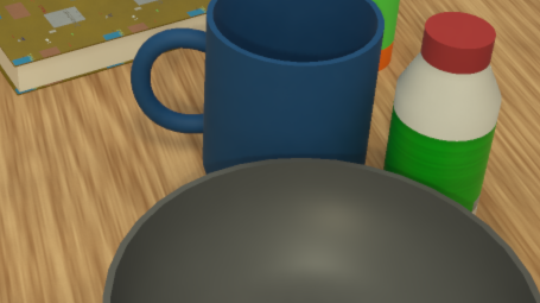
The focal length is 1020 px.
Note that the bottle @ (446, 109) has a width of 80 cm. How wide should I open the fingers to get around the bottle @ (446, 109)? About 4.4 cm, going by the photo. Is 80 cm a typo?
